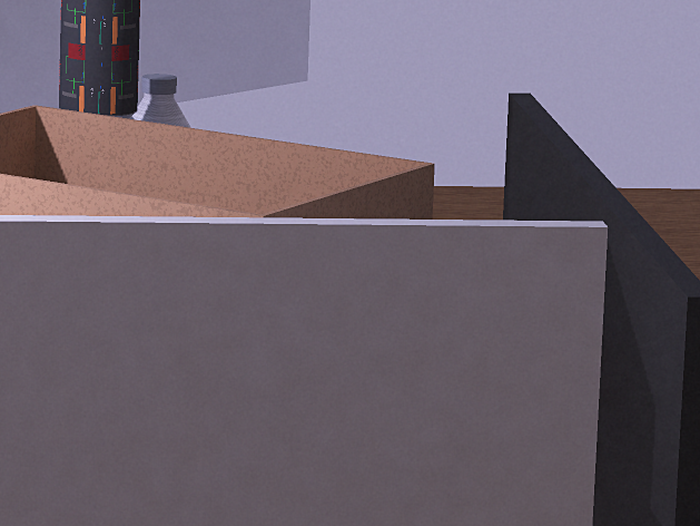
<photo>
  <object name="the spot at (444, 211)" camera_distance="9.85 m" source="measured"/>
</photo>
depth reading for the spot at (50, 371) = 3.69 m
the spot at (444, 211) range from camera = 9.85 m
